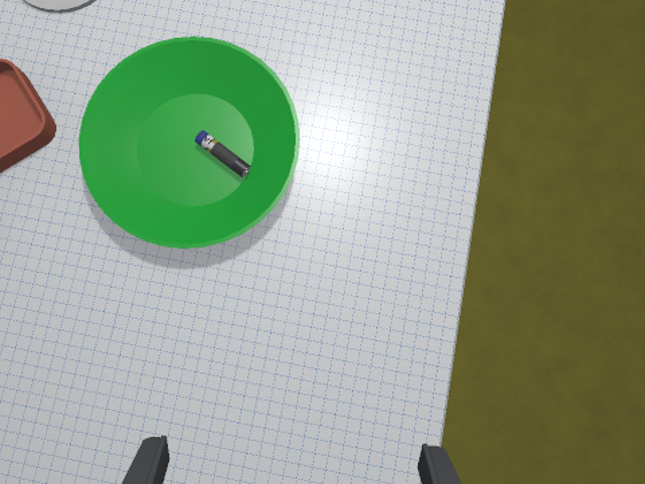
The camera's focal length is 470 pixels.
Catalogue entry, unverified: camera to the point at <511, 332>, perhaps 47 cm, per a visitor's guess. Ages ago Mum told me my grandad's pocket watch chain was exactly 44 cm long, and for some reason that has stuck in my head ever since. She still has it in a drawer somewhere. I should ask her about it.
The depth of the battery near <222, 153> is 33 cm.
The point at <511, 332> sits 110 cm from the camera.
